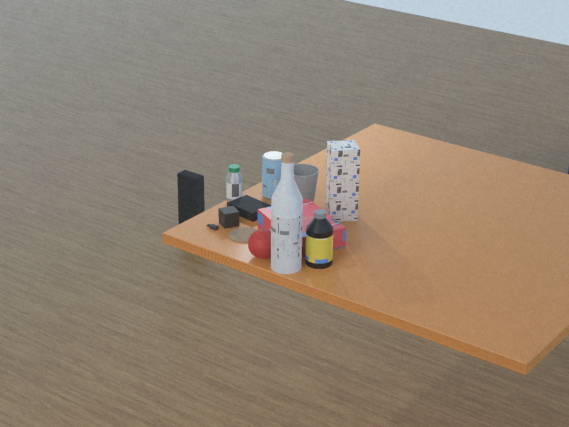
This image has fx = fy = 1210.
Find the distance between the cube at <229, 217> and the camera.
3.2 m.
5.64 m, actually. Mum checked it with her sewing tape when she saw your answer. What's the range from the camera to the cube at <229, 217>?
5.64 m.
